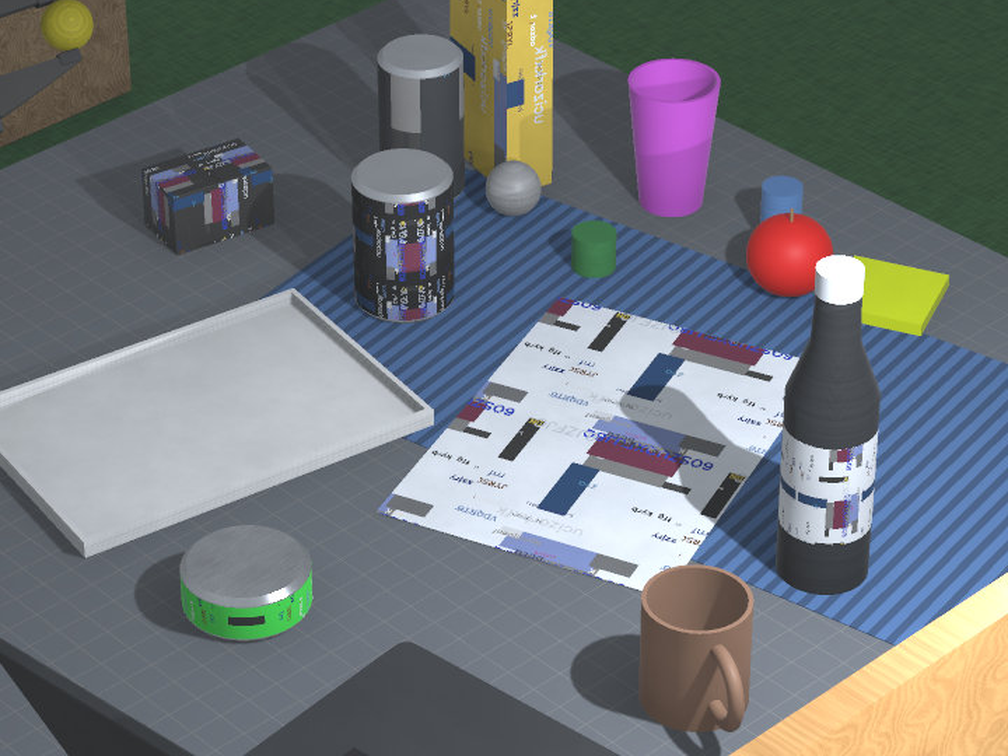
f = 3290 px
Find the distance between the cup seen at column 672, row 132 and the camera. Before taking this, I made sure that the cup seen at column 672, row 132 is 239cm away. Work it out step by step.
Distance from the camera ~ 239.0 cm, as given
Answer: 239.0 cm
